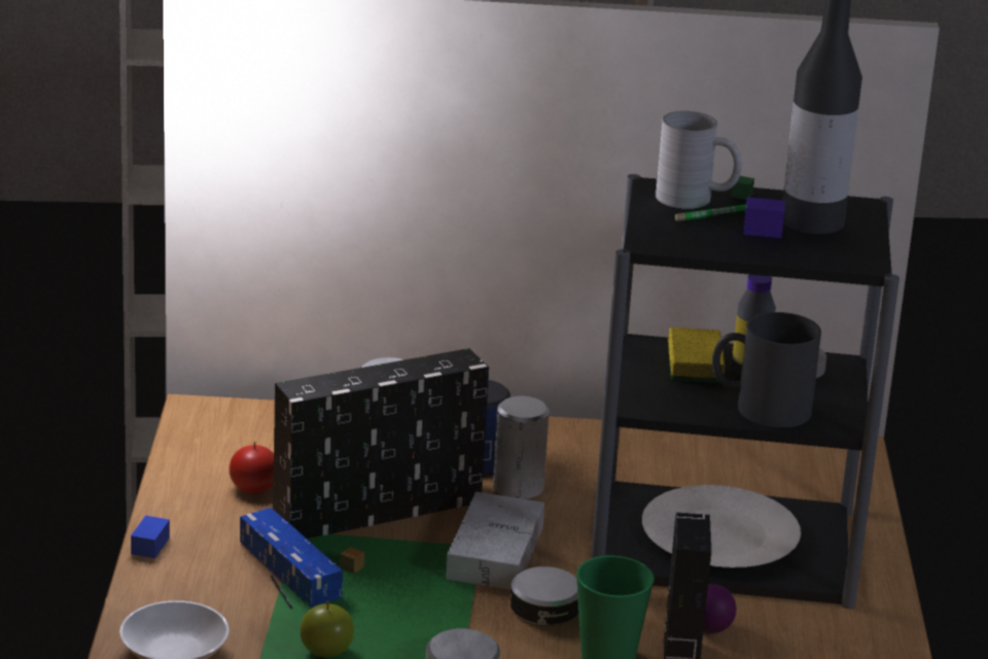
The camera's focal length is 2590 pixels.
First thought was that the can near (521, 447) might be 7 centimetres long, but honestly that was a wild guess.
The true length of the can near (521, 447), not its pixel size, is 13 centimetres.
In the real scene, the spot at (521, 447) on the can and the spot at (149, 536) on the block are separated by 49 centimetres, point to point.
